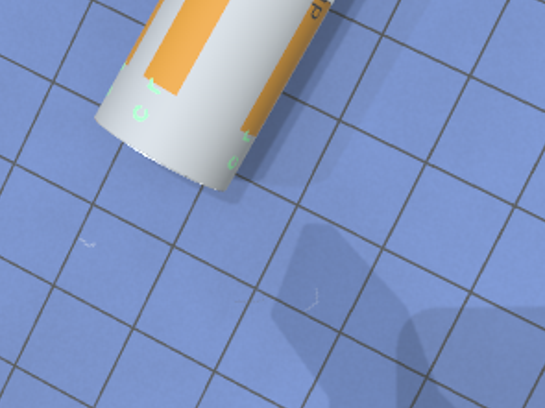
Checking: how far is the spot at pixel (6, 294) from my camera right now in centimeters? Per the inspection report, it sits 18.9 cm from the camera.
18.9 cm
